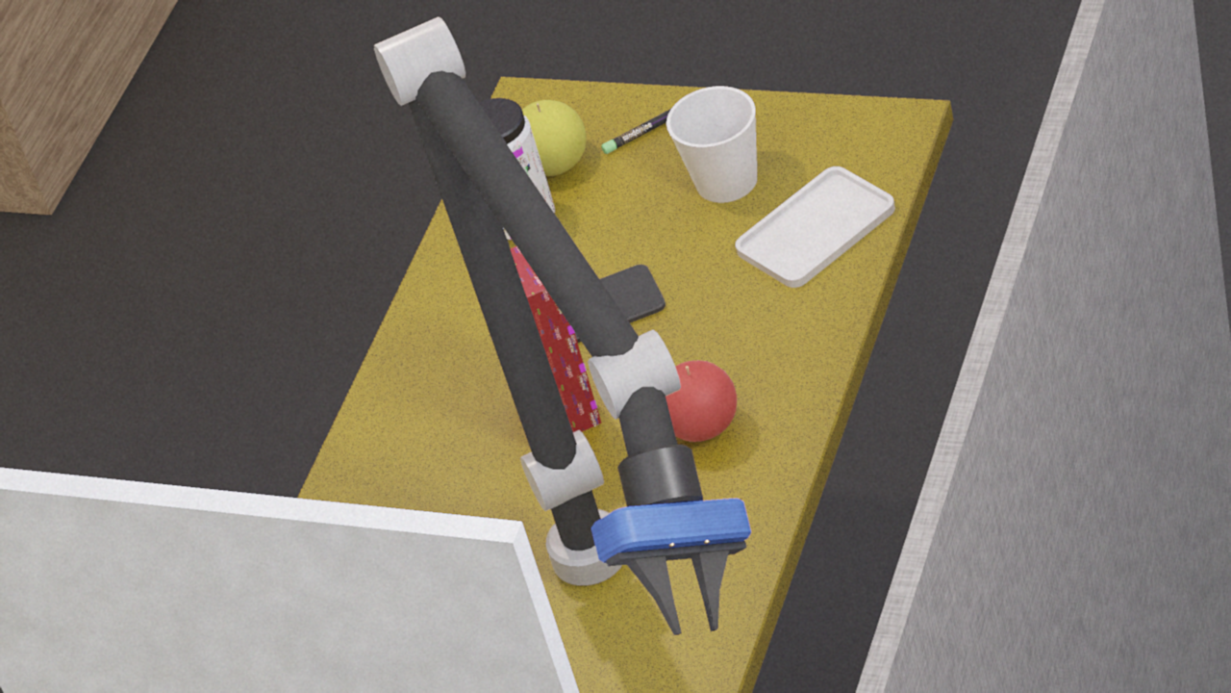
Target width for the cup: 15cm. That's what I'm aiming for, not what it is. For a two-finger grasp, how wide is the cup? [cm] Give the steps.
Depth ≈ 339.3 cm
Opposite edges: (676, 145), (755, 143)
Span in the image = √((755 − 676)² + (145 − 143)²) = 79 px
Focal length ≈ 3380 px
Physical span = depth × span in the image / focal length = 339.3 × 79 / 3380 = 7.9 cm
